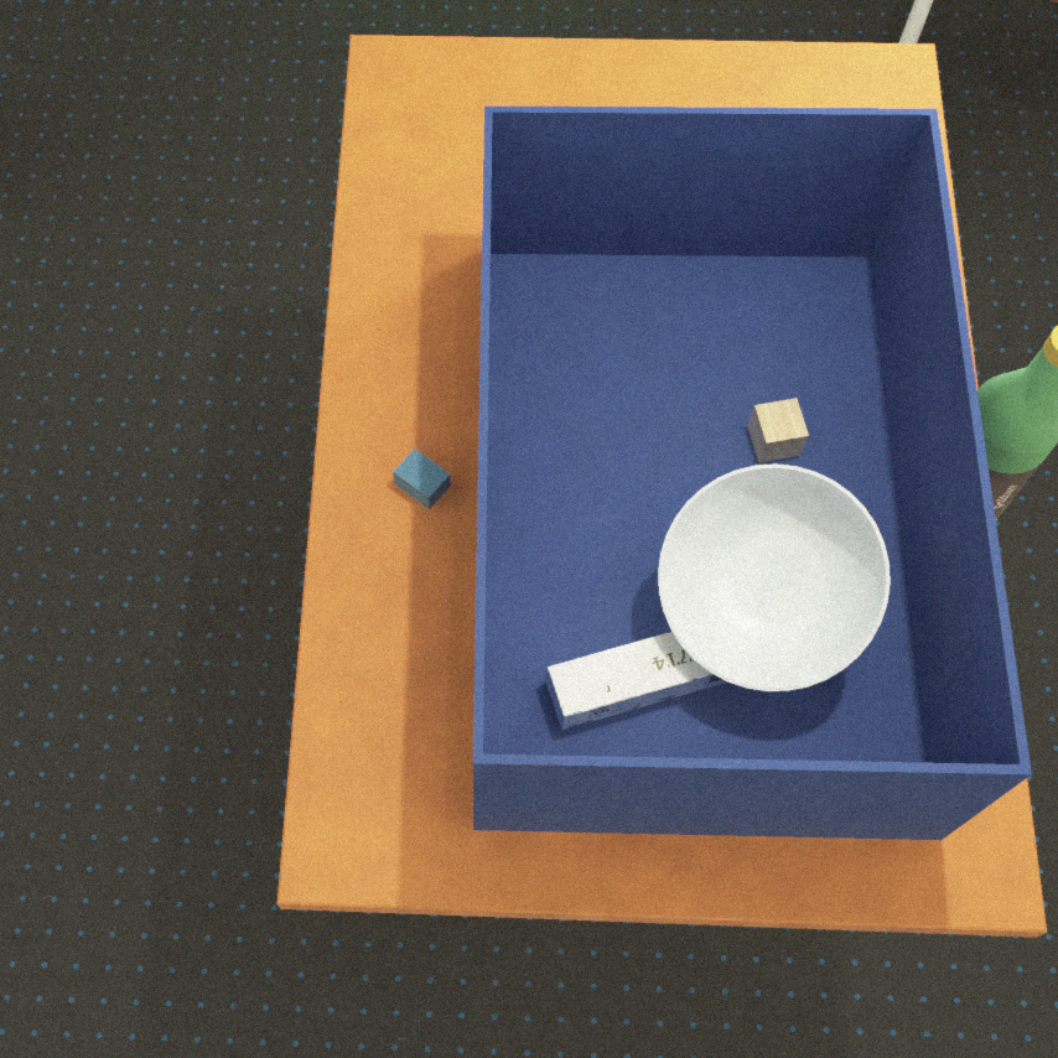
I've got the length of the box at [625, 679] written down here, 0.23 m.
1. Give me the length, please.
0.23 m.
